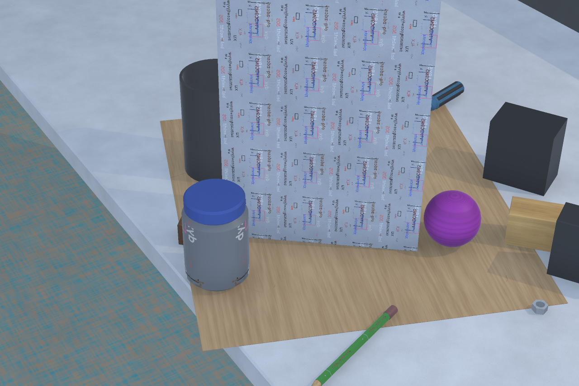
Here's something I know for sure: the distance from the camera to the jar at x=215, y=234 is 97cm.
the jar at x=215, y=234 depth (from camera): 97cm
